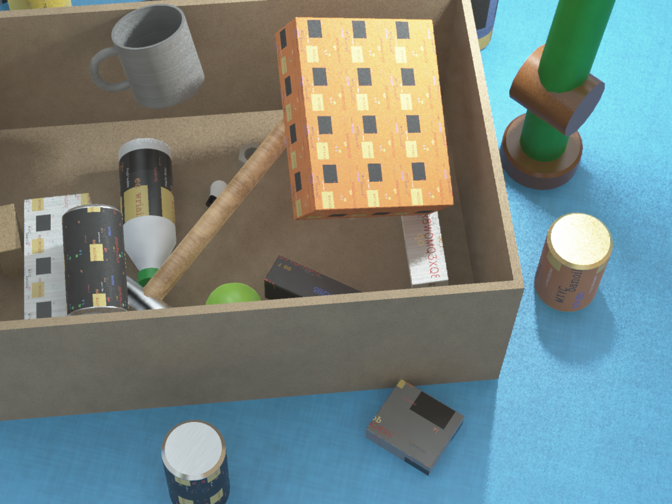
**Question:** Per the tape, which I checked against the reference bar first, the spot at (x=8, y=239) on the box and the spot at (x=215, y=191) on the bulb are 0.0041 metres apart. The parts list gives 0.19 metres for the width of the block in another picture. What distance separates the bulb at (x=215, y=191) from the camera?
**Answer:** 1.78 metres

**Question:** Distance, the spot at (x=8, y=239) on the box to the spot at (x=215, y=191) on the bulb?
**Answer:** I think there's been a mix-up: it looks like 0.25 metres, not 0.0041 metres.

